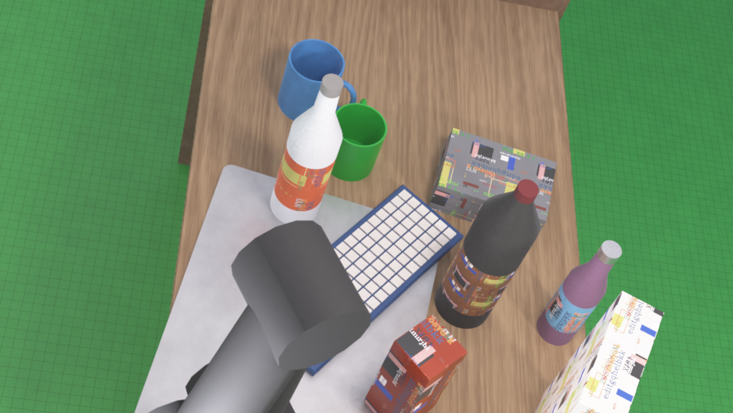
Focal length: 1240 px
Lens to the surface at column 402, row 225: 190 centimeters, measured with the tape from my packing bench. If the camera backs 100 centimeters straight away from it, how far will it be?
290 centimeters.
